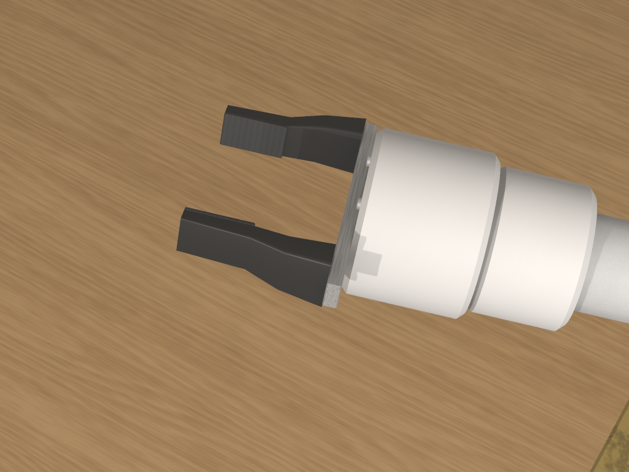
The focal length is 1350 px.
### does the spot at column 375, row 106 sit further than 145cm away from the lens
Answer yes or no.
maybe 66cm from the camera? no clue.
Yes

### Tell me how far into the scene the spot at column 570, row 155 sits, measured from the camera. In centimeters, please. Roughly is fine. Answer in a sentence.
The camera depth at the spot at column 570, row 155 is 206cm.

